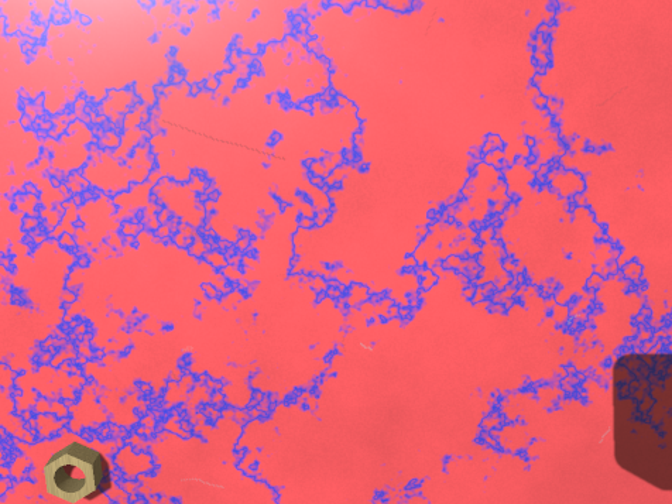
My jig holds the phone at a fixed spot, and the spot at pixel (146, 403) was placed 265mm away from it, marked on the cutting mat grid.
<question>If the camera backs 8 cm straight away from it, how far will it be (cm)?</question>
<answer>34.5 cm.</answer>
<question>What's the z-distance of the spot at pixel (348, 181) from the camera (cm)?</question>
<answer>24.6 cm.</answer>
